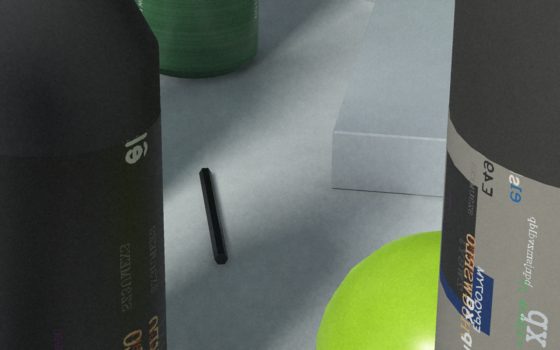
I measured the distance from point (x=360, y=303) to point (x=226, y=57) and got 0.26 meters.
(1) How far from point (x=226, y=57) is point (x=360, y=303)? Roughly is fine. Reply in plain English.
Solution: I get 0.26 meters.
